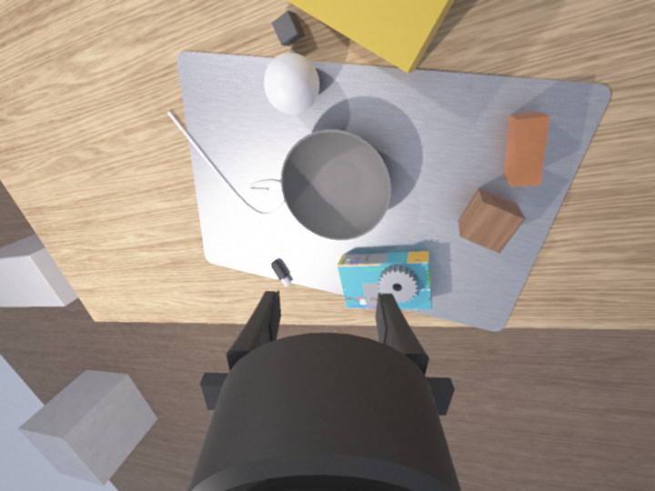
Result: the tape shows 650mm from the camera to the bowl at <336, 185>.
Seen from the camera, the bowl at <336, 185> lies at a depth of 650mm.
